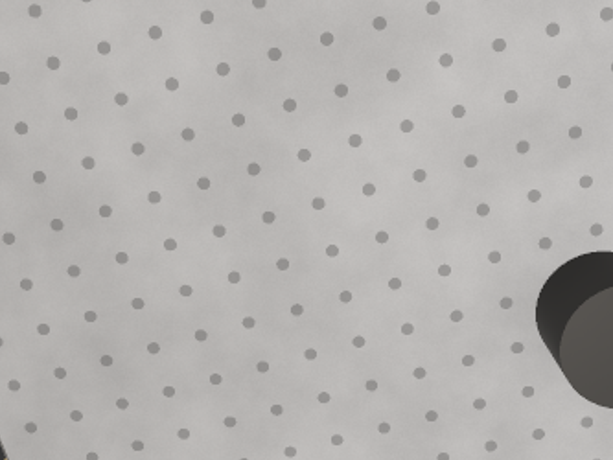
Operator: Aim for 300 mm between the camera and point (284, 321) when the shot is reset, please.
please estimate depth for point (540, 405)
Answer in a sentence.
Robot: The camera is separated from point (540, 405) by 426 mm.
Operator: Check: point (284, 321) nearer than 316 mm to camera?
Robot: no
